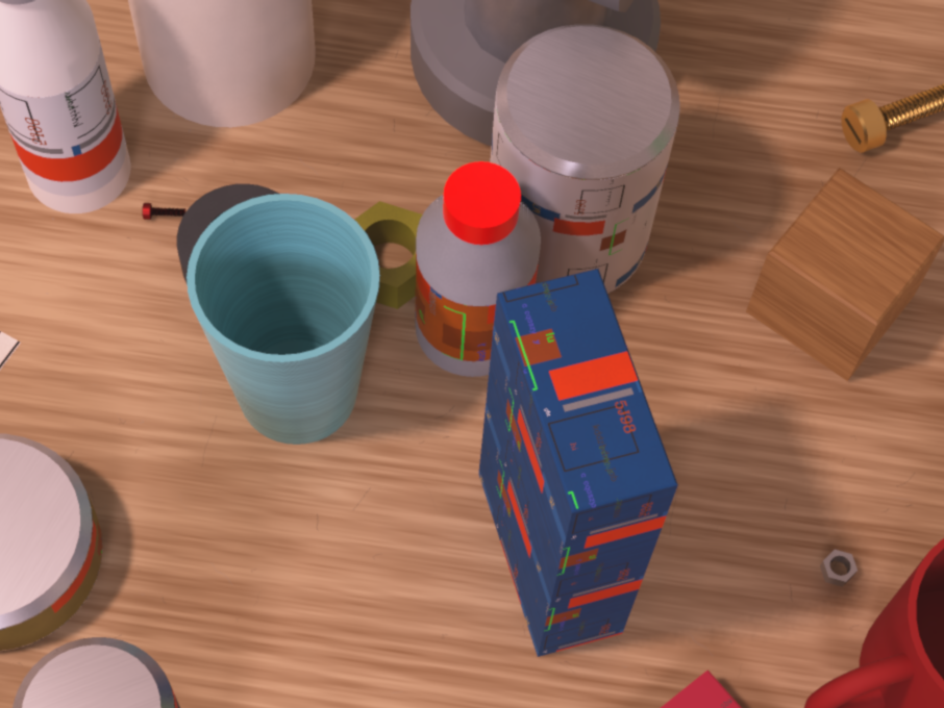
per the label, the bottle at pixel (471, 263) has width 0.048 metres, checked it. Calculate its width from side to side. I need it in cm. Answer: 4.8 cm
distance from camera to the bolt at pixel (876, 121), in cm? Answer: 81 cm
